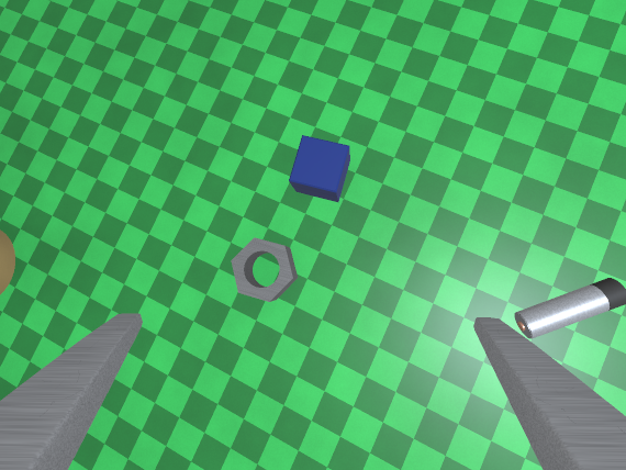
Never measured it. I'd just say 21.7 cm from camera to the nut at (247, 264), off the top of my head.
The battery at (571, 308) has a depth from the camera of 18 cm.
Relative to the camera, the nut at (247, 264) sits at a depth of 20.4 cm.
